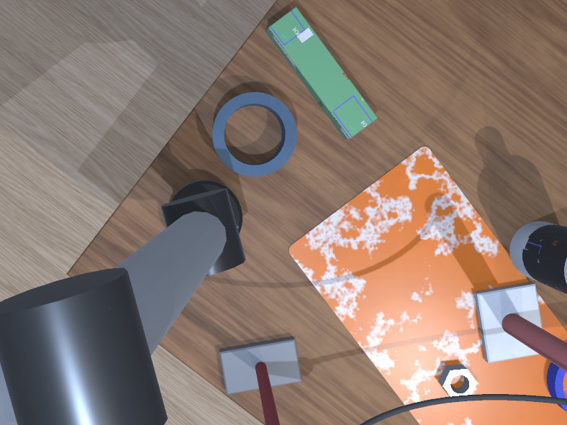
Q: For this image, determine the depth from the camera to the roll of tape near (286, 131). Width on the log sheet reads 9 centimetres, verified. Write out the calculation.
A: Physical span = 9.0 cm (from the question)
Opposite edges: (217, 115), (291, 152)
Span in pixels = sqrt((291 - 217)^2 + (152 - 115)^2) = 83 px
Focal length: about 740 px
Distance from the camera = focal length * physical span / span in pixels = 740 * 9.0 / 83 = 80.2 cm
